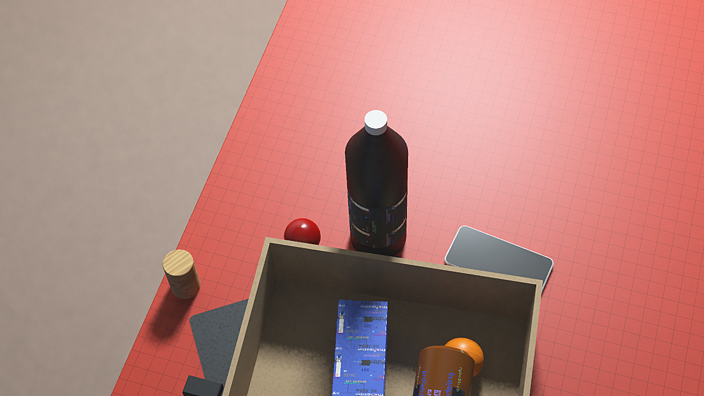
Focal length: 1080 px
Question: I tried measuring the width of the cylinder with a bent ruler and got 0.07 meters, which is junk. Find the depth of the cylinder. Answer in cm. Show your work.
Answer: Actual size: about 4.4 cm
Edge pixels: (167, 279), (196, 269)
Size in pixels = sqrt((196 - 167)^2 + (279 - 269)^2) = 31 px
Depth = focal length * actual size / size in pixels = 1080 * 4.4 / 31 = 153.3 cm
